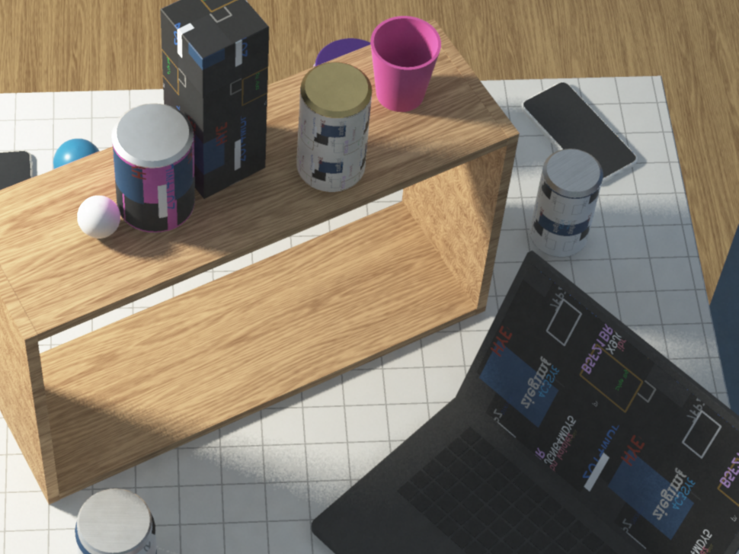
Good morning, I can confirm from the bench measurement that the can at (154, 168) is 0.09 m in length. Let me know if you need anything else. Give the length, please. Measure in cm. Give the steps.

Actual size = 9.0 cm (given)
So the length is 9.0 cm.
